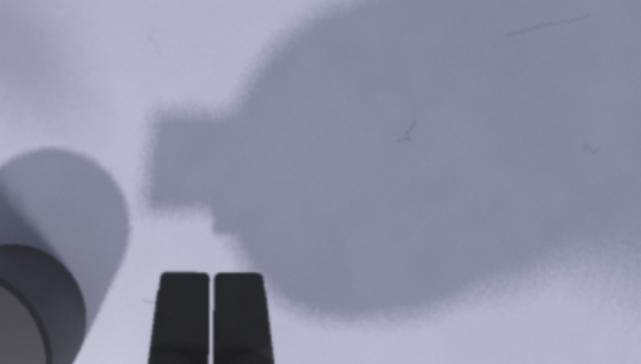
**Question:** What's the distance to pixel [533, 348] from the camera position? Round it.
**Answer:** Approximately 0.22 meters.

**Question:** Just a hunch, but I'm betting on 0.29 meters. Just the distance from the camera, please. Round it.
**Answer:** 0.22 meters, roughly.

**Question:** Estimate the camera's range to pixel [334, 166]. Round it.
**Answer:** Looks like 0.21 meters.

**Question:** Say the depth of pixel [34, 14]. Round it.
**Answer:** Somewhere near 0.19 meters.

